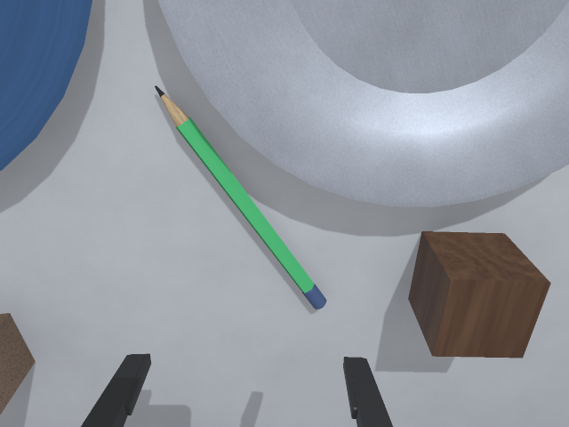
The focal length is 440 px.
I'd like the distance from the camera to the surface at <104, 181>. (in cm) Roughly 21.4 cm
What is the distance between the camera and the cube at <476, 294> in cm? Roughly 19.3 cm
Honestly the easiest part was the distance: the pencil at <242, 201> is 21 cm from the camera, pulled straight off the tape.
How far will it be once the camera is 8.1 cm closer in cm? 12.9 cm
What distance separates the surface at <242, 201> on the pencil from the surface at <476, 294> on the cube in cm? Roughly 11.3 cm
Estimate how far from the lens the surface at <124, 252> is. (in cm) Roughly 23.1 cm
